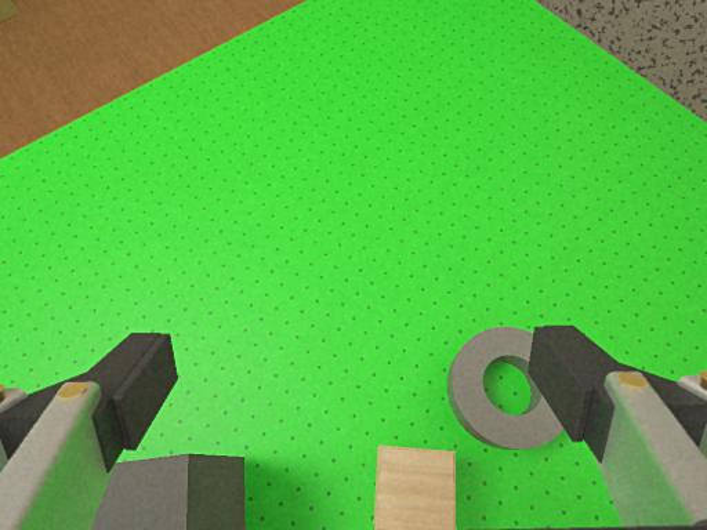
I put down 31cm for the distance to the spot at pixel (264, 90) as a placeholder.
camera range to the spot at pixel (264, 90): 35.9cm
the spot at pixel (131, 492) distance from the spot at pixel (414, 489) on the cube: 12cm
